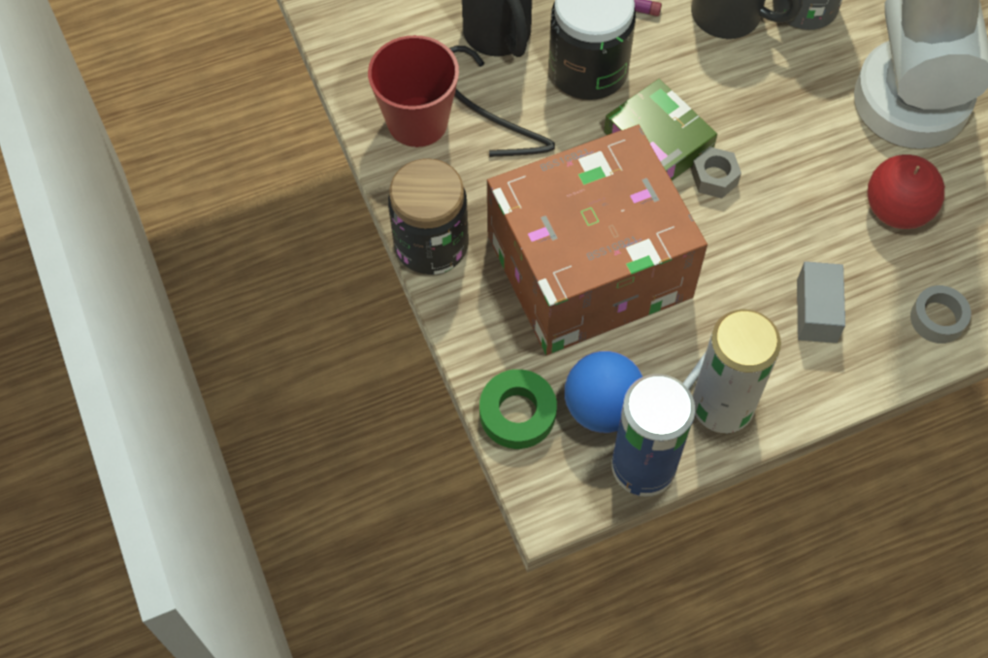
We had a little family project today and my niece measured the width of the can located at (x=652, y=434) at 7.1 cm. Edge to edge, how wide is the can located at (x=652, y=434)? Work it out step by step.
Physical size ≈ 7.1 cm (given)
So the width is 7.1 cm.
